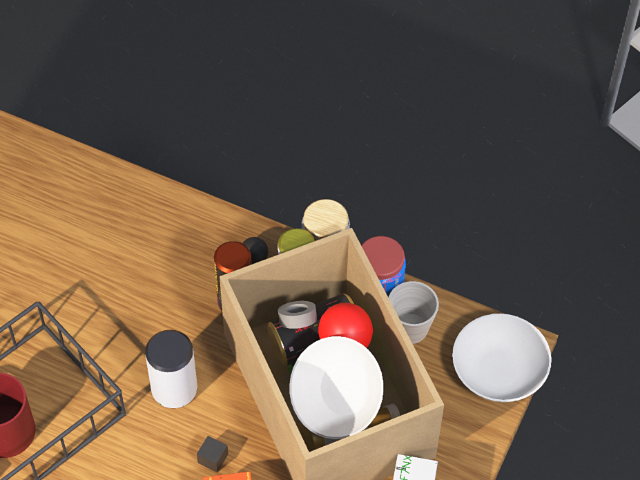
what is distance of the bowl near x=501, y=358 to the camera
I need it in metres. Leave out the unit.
2.54
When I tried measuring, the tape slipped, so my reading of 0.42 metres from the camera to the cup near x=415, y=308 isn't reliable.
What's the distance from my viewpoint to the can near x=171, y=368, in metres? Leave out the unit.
2.39
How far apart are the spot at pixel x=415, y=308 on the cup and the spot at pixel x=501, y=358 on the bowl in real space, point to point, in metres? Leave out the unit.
0.15
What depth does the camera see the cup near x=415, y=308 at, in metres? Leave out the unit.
2.56
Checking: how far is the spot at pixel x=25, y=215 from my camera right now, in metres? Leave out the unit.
2.66
